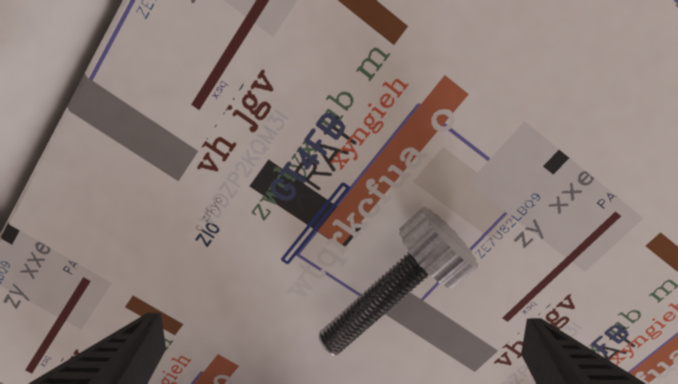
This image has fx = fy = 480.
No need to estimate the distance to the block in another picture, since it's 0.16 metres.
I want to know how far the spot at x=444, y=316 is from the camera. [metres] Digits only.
0.2

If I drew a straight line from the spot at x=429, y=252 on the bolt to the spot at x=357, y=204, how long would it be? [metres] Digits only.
0.04

